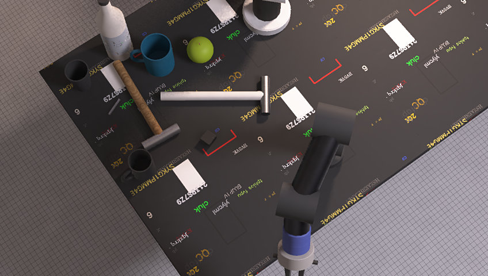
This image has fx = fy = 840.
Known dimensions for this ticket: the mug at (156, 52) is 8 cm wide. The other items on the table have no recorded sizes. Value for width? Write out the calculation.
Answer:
Actual span = 8.0 cm (as stated)
So the width is 8.0 cm.
